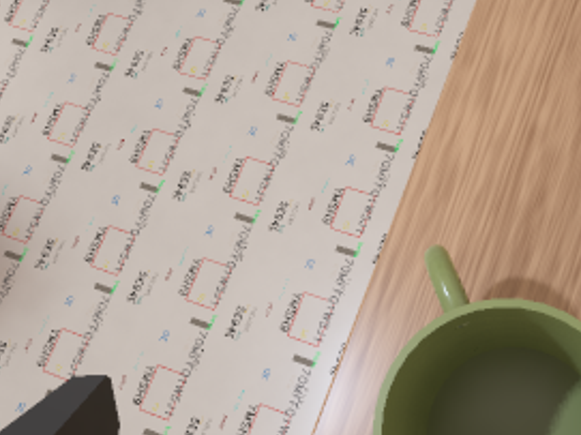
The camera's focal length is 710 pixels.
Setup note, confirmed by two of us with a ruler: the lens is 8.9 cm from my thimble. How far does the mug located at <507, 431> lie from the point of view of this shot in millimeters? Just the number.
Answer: 305
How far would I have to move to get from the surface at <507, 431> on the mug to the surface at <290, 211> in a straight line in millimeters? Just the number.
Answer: 873
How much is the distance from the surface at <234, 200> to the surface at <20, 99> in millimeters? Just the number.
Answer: 465
